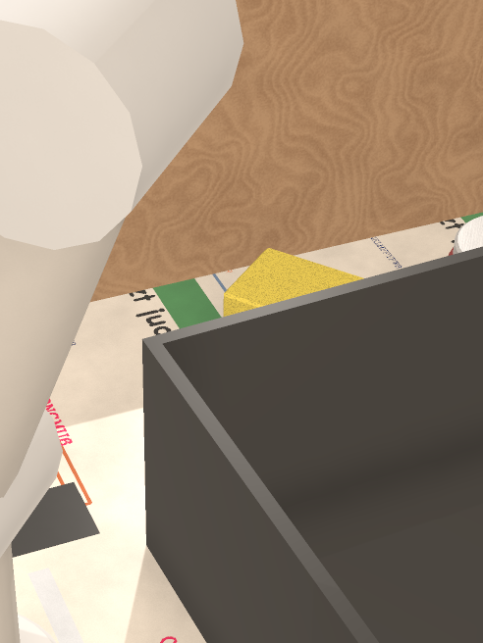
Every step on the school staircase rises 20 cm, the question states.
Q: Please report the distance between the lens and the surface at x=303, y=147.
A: 142.8 cm
